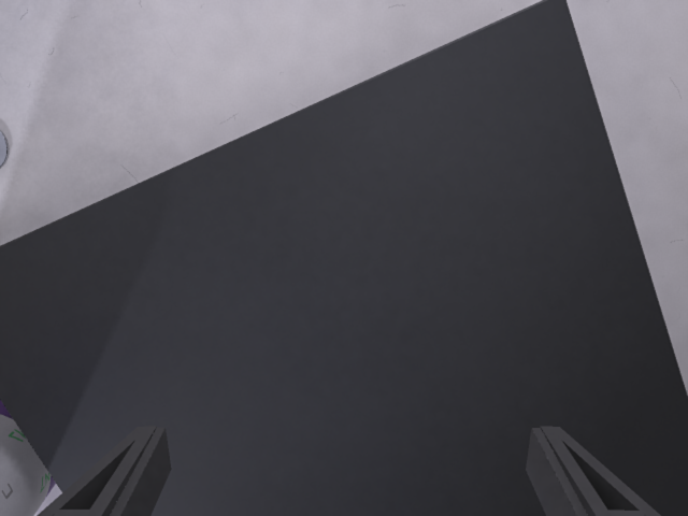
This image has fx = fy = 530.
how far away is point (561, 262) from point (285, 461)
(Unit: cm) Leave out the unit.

14

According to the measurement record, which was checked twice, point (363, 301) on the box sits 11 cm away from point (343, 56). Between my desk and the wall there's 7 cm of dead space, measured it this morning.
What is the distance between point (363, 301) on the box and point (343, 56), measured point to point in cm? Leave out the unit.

11

